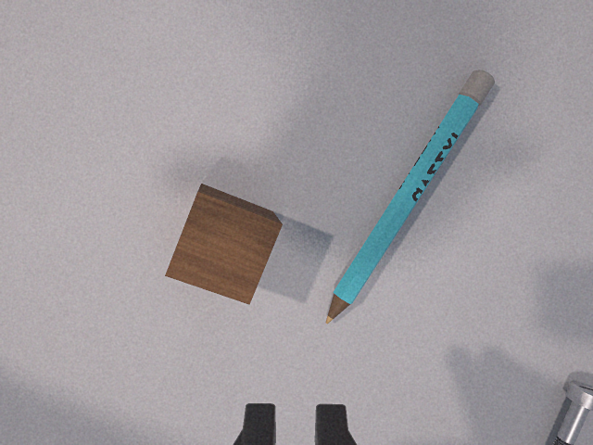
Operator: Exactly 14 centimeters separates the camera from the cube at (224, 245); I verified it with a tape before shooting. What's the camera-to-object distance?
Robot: 14 centimeters
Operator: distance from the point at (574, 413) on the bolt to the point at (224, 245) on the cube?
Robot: 16.4 centimeters
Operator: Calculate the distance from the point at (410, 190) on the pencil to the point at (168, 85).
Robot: 9.1 centimeters
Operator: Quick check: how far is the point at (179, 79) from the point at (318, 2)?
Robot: 5.4 centimeters
